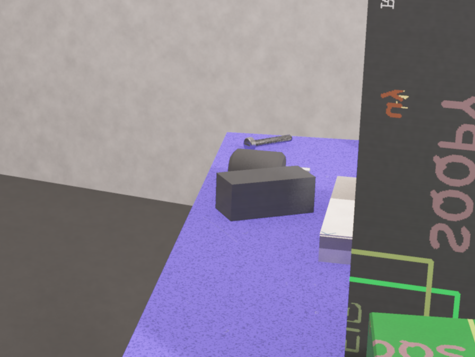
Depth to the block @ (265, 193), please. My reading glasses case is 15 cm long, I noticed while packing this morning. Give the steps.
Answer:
Real size ~ 6.6 cm
Endpoints: (216, 197), (314, 188)
Size in the image = sqrt((314 - 216)**2 + (197 - 188)**2) = 98 px
Focal length ~ 1030 px
Depth = focal length * real size / size in the image = 1030 * 6.6 / 98 = 69.4 cm
